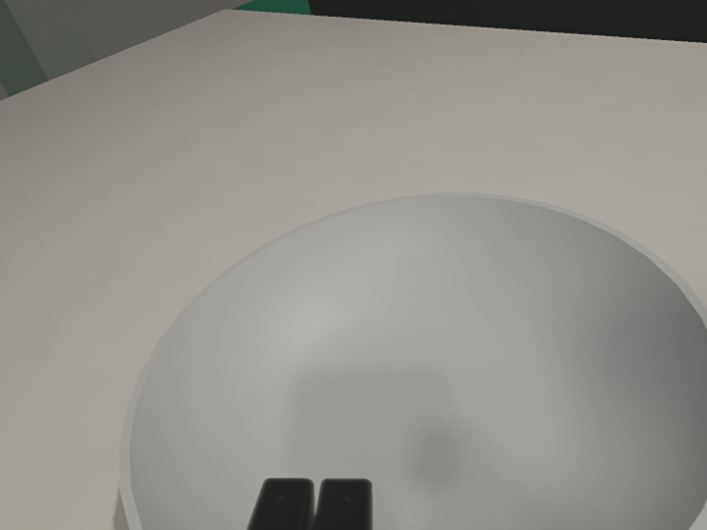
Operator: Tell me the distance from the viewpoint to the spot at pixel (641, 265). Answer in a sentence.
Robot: Measured from the camera, the spot at pixel (641, 265) is 7.2 inches away.
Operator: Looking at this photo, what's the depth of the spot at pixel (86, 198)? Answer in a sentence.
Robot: The camera is separated from the spot at pixel (86, 198) by 16.1 inches.
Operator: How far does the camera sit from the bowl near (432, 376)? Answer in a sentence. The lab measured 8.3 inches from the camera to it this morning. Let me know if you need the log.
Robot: Relative to the camera, the bowl near (432, 376) sits at a depth of 8.3 inches.
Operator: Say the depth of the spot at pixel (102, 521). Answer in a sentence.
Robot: Relative to the camera, the spot at pixel (102, 521) sits at a depth of 7.8 inches.
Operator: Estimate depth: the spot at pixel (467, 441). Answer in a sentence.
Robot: The camera depth at the spot at pixel (467, 441) is 7.3 inches.
